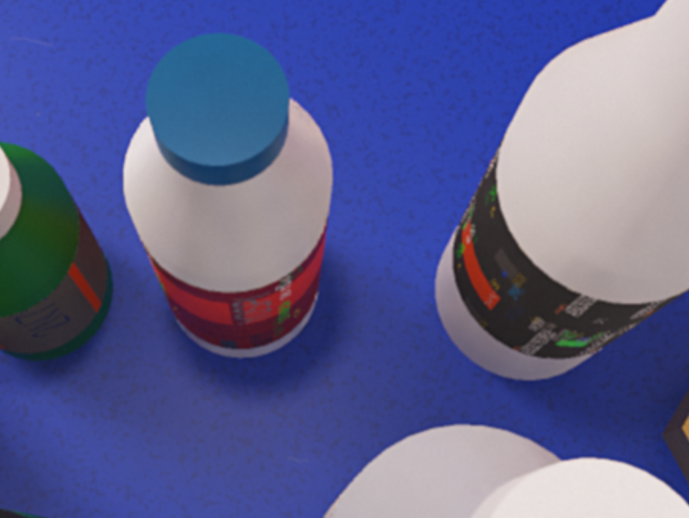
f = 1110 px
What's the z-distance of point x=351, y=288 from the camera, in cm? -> 38.3 centimetres from the camera.
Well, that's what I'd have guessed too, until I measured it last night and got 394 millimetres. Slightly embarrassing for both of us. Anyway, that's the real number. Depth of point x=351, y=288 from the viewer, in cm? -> 39.4 centimetres, as you mentioned.
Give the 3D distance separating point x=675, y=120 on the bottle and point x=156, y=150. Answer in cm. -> It comes to 11.5 centimetres.
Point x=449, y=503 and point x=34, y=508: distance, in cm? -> It comes to 21.5 centimetres.
